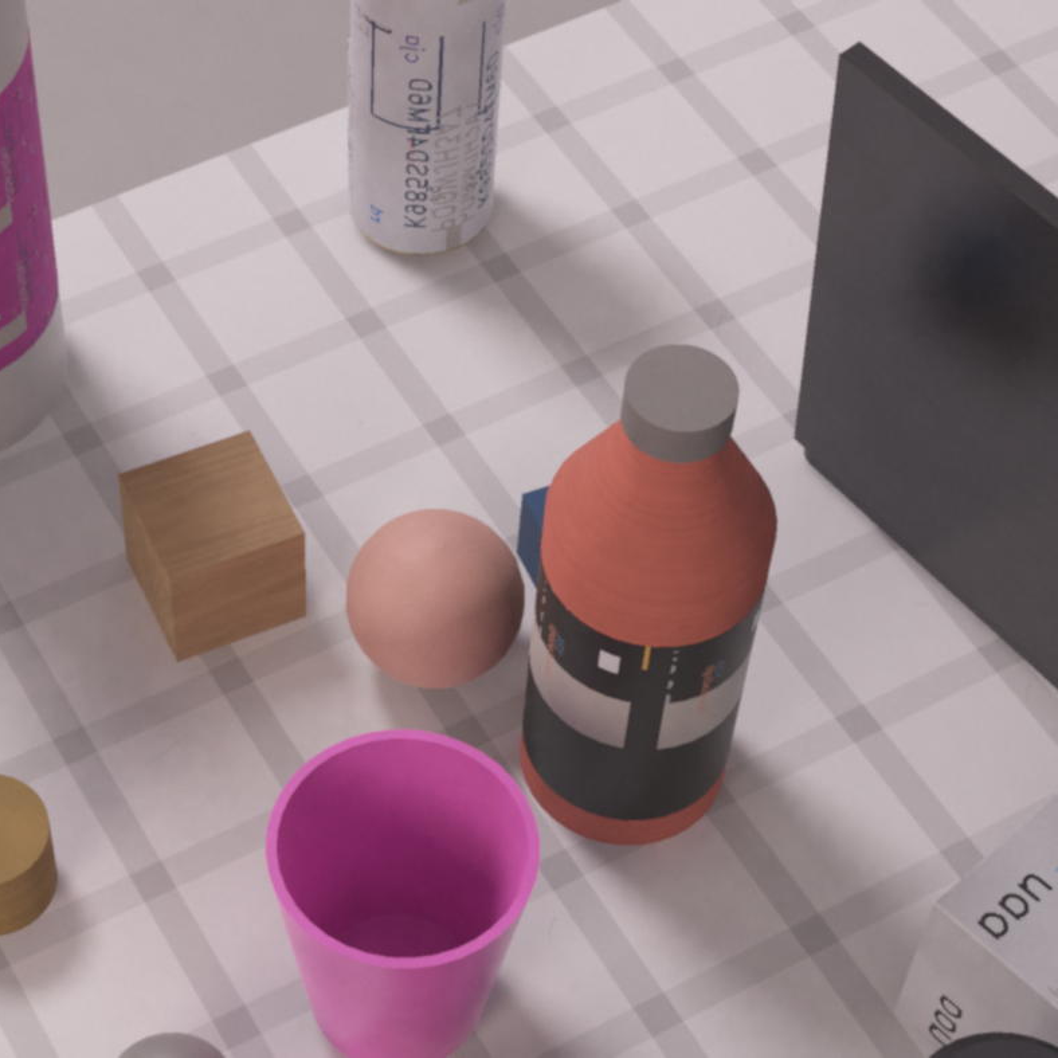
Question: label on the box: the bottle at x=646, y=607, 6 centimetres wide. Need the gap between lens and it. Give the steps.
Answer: True size ≈ 6.0 cm (as stated)
Endpoints: (538, 572), (759, 616)
Size in pixels = sqrt((759 - 538)^2 + (616 - 572)^2) = 225 px
Focal length ≈ 2700 px
Depth = focal length * true size / size in pixels = 2700 * 6.0 / 225 = 72.0 cm
